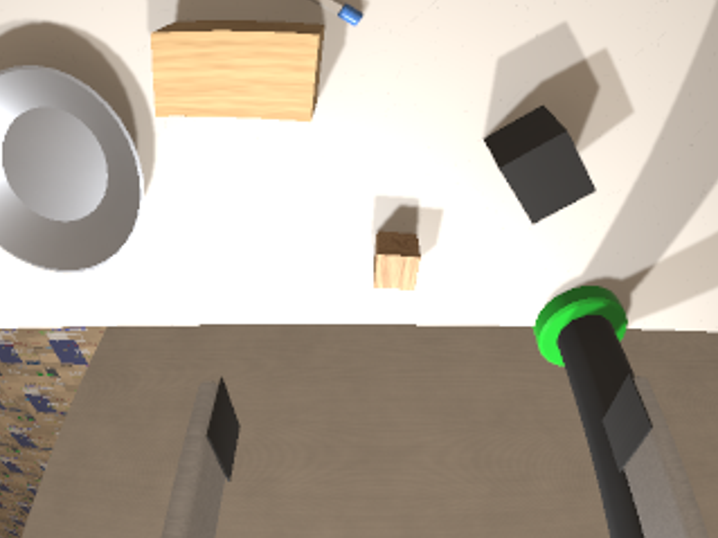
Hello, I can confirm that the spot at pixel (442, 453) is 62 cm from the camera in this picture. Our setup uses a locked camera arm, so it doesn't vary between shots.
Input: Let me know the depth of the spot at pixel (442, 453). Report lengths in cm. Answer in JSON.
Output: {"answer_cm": 62}
